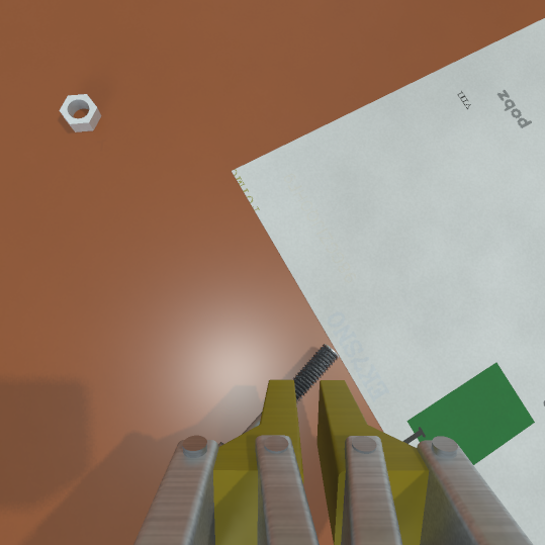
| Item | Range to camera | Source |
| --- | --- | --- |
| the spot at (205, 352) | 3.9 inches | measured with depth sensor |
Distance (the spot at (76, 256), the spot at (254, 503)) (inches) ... 2.6
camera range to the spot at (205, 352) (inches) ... 3.9
